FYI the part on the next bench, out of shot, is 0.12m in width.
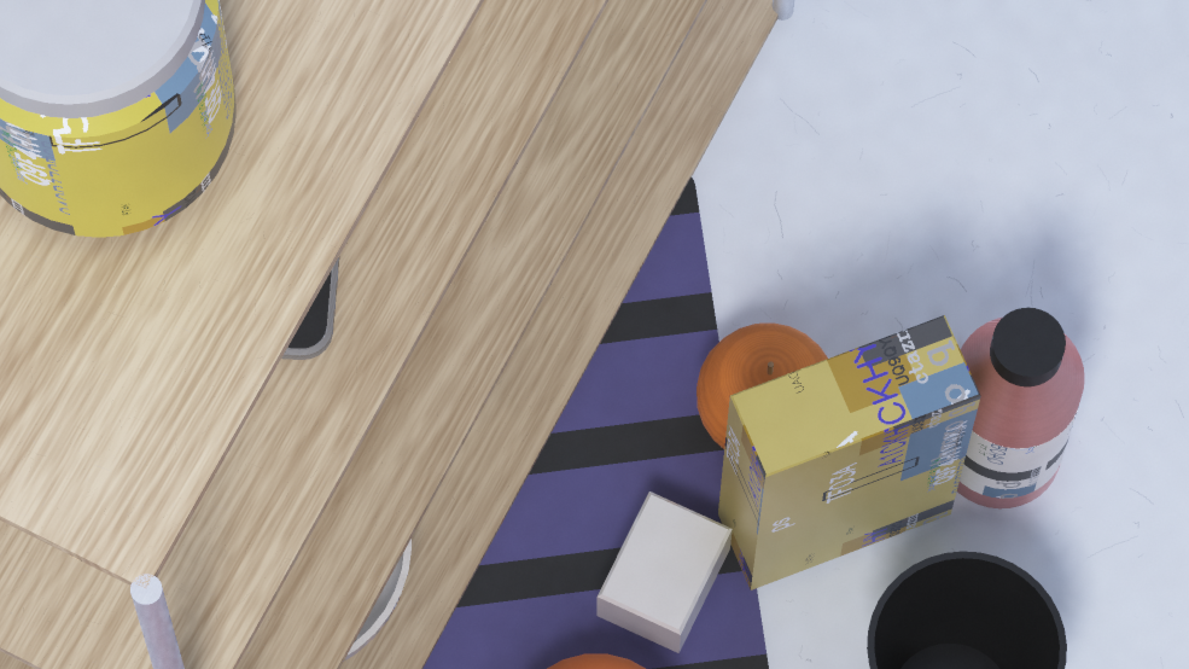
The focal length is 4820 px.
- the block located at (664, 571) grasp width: 0.04m
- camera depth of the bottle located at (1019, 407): 1.99m
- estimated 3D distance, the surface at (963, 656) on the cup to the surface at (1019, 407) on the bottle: 0.13m
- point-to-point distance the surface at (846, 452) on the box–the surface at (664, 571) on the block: 0.14m
